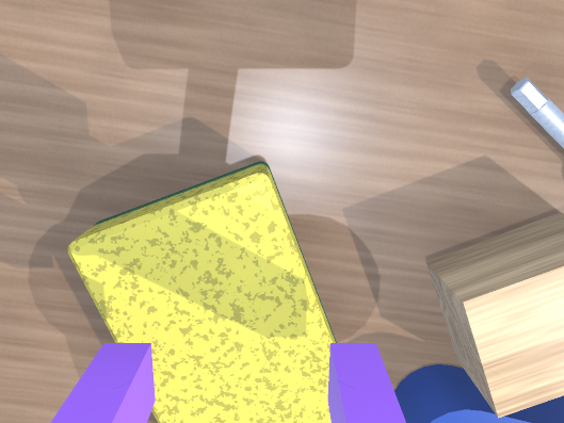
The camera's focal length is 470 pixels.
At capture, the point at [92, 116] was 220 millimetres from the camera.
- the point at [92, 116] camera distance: 220 millimetres
